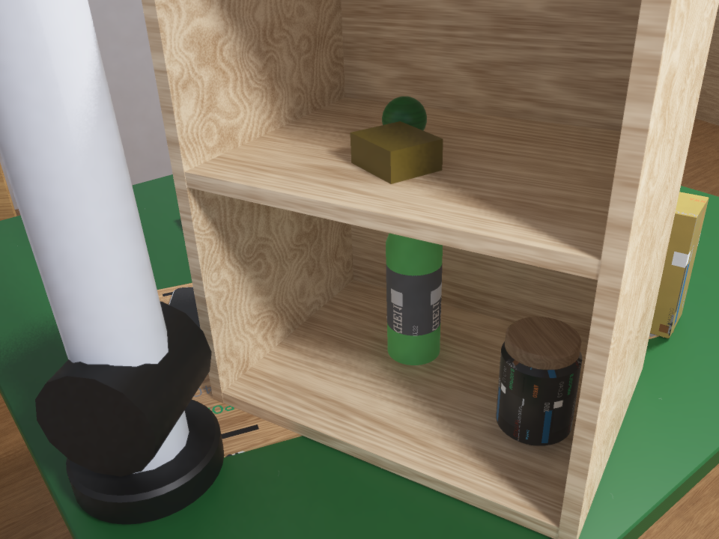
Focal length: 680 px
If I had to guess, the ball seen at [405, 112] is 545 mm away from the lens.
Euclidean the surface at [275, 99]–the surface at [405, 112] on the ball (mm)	148
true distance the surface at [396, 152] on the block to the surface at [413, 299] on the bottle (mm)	208
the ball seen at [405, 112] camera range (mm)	625
